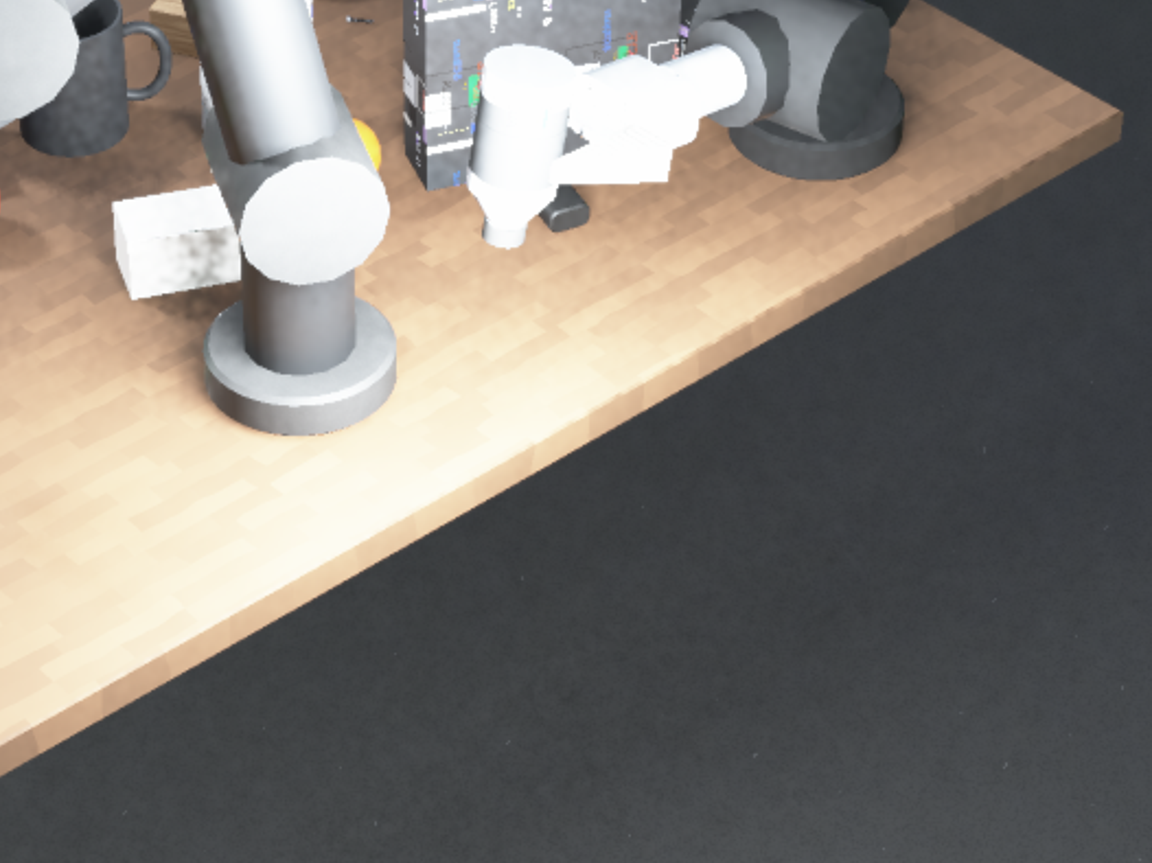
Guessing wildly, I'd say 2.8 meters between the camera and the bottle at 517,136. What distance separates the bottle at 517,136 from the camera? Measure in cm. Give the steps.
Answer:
Real span ≈ 6.1 cm
Edges: (473, 139), (562, 154)
Apparent span = sqrt((562 - 473)^2 + (154 - 139)^2) = 90 px
Focal length ≈ 3860 px
Distance from the camera = focal length * real span / apparent span = 3860 * 6.1 / 90 = 261.6 cm
